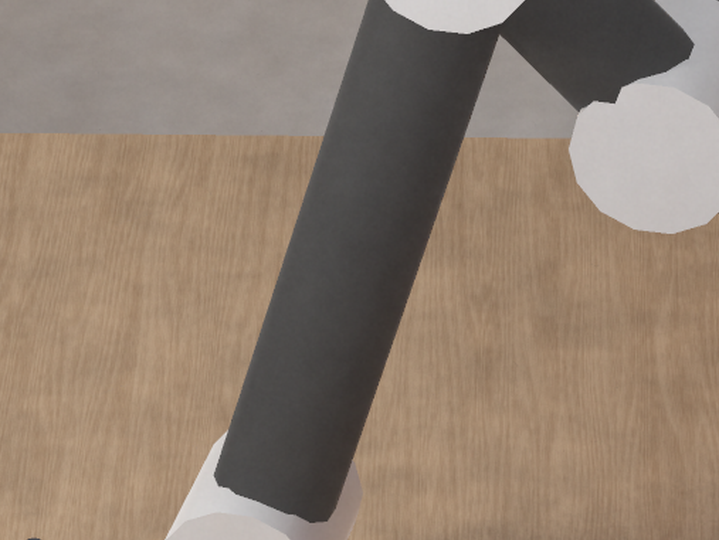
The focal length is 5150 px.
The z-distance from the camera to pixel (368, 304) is 8.9ft.
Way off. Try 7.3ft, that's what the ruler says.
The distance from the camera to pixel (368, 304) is 7.3ft.
